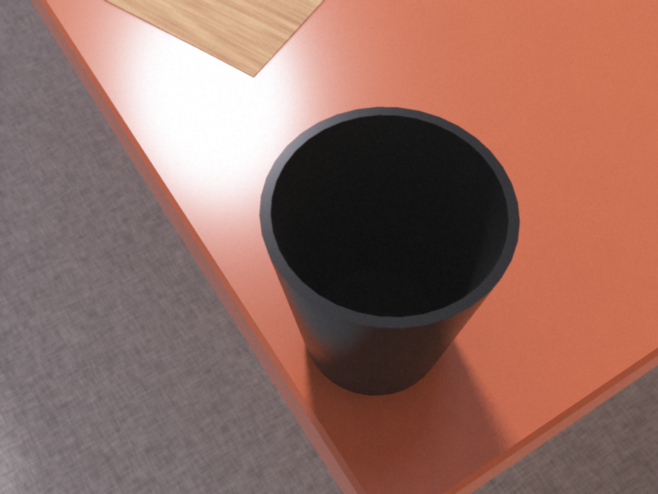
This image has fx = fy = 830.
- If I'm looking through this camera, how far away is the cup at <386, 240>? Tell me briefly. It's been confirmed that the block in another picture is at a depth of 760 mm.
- About 281 mm.
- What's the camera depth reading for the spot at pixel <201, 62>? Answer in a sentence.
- It's about 347 mm away.
